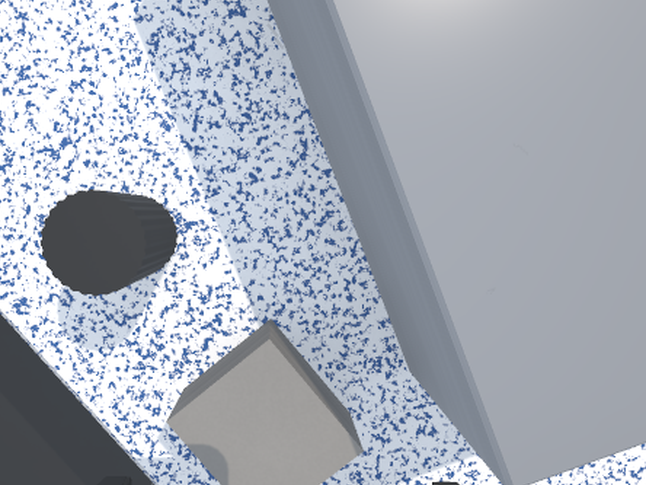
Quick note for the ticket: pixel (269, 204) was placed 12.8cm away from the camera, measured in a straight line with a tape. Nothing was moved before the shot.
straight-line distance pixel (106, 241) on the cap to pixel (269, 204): 4.5cm
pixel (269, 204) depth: 12.8cm
